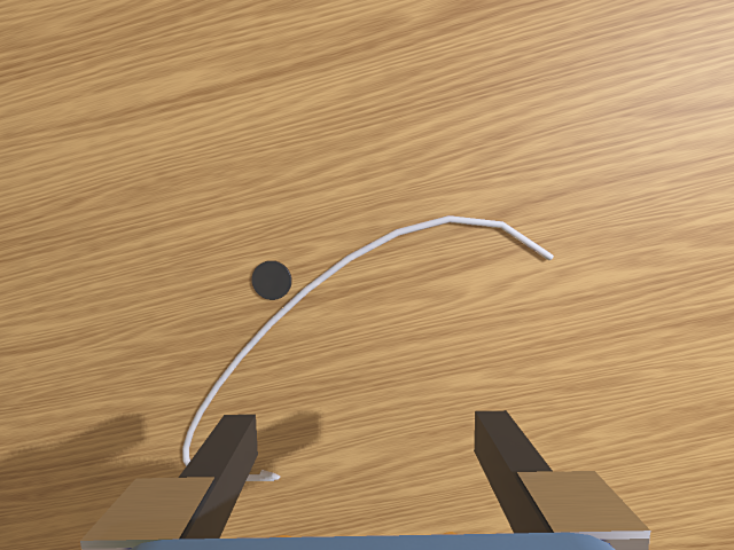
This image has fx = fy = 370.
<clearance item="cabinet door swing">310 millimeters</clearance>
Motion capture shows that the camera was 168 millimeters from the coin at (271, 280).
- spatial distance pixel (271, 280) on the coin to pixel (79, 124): 106 millimeters.
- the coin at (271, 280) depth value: 168 millimeters.
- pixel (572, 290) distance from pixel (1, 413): 280 millimeters.
